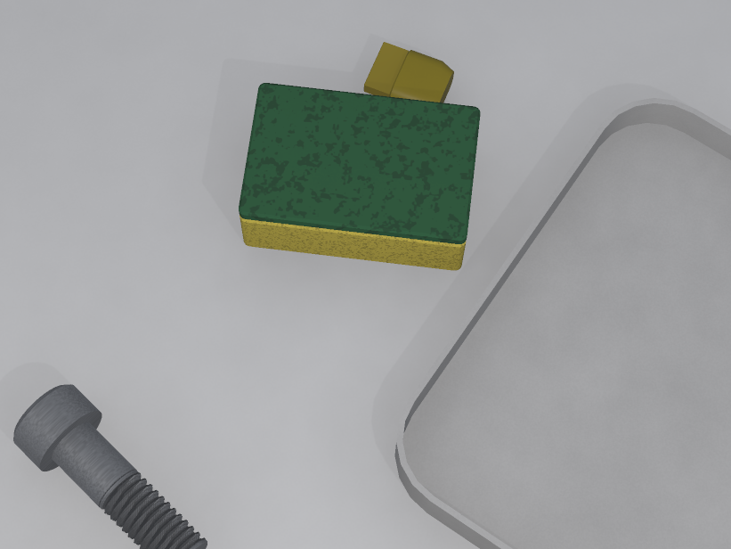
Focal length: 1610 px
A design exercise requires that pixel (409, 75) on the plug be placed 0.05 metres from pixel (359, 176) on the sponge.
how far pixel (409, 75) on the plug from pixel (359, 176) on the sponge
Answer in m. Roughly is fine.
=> 0.06 metres.
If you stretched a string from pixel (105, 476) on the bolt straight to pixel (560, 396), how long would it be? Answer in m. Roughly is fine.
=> 0.18 metres.
